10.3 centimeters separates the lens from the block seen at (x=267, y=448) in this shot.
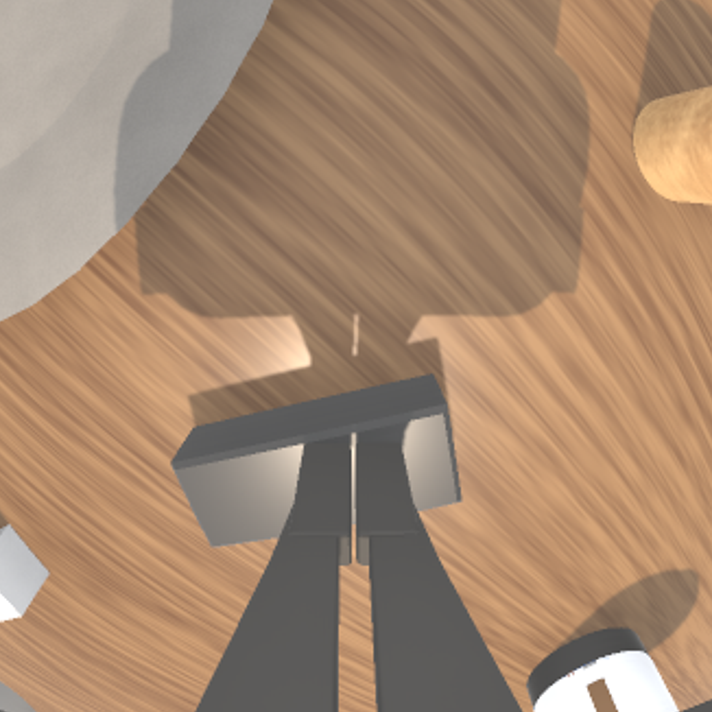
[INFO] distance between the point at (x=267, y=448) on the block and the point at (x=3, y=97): 12.6 centimeters
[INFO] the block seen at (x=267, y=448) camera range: 10.3 centimeters
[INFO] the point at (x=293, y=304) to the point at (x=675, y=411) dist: 12.5 centimeters
